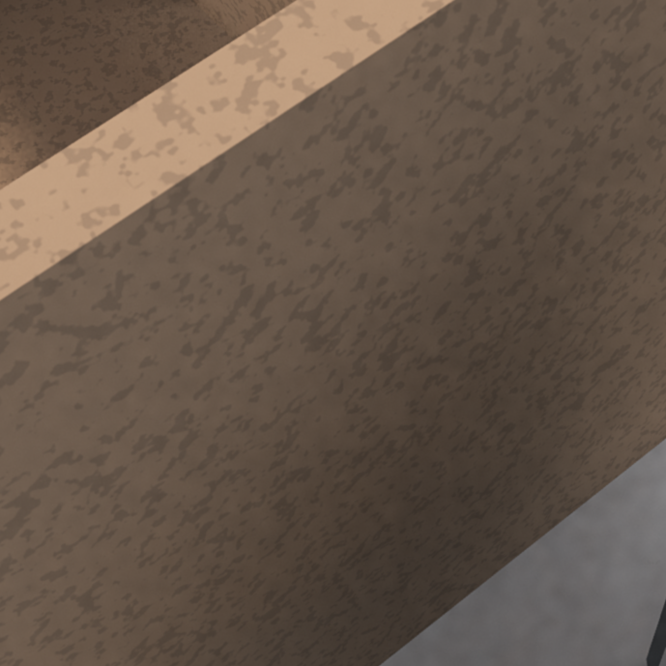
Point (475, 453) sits 28 cm from the camera.
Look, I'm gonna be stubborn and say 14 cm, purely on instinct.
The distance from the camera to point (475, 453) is 28 cm.
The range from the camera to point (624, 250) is 25.4 cm.
